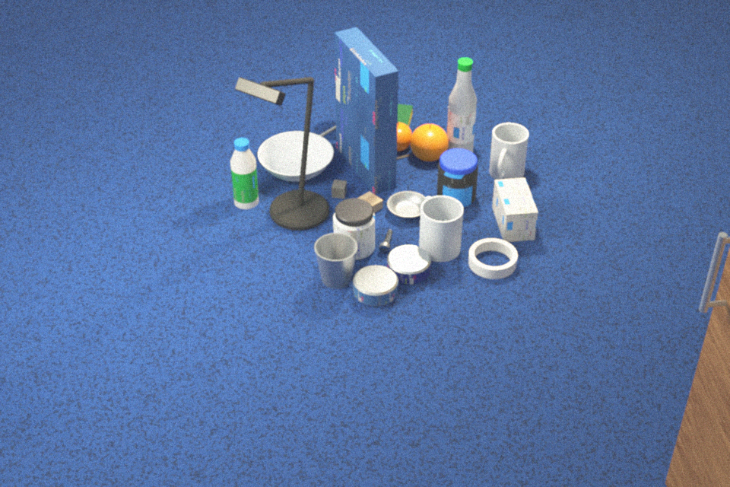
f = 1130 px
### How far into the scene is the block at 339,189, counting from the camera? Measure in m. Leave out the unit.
2.38

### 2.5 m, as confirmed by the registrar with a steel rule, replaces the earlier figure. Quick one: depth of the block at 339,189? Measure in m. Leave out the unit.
2.5

